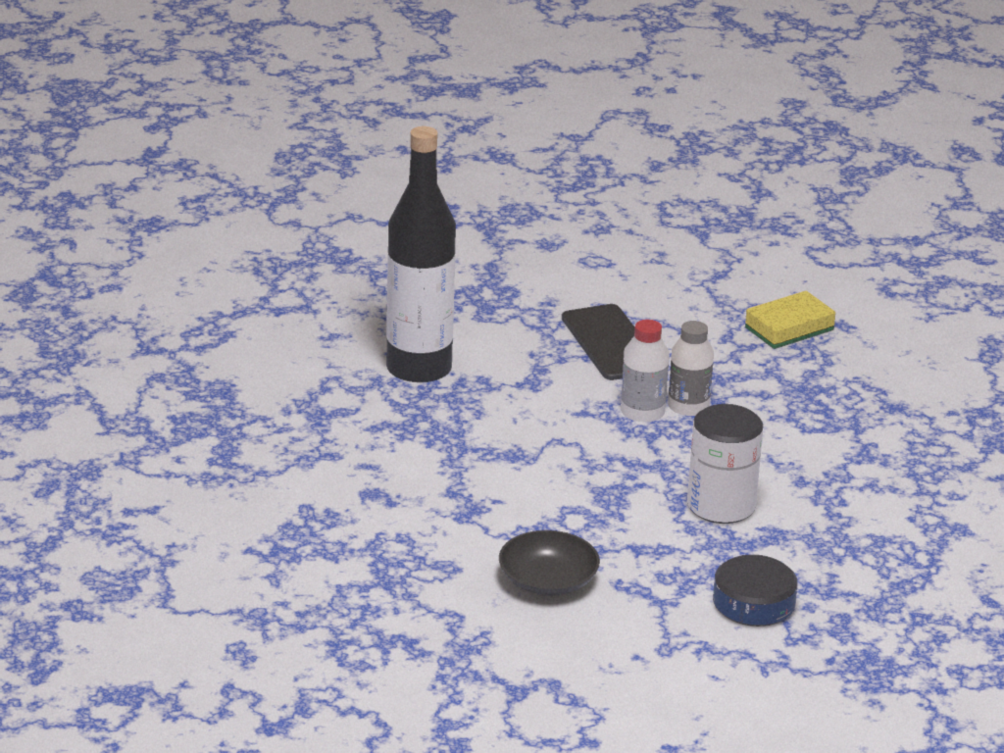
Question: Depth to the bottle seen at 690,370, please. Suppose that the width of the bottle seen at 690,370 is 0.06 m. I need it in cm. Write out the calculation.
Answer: Physical size ≈ 6.0 cm (as stated)
Edges: (671, 366), (712, 369)
Size in the image = √((712 - 671)² + (369 - 366)²) = 41 px
Focal length ≈ 2940 px
Distance from the camera = focal length × physical size / size in the image = 2940 × 6.0 / 41 = 430.2 cm
